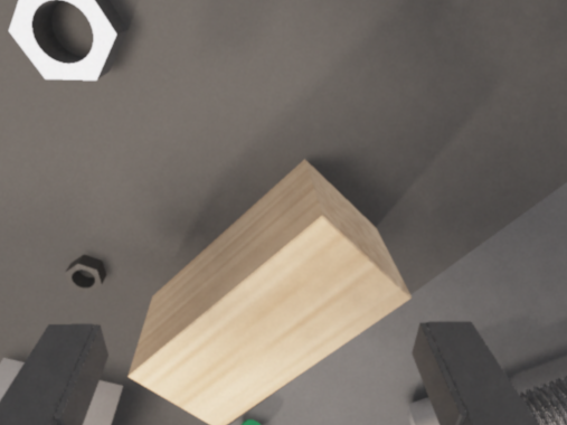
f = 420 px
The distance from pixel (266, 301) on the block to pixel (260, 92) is 5.1 centimetres.
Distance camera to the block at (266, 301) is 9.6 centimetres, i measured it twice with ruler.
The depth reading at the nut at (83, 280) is 12.5 centimetres.
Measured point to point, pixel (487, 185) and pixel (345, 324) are 5.8 centimetres apart.
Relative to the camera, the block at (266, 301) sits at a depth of 9.6 centimetres.
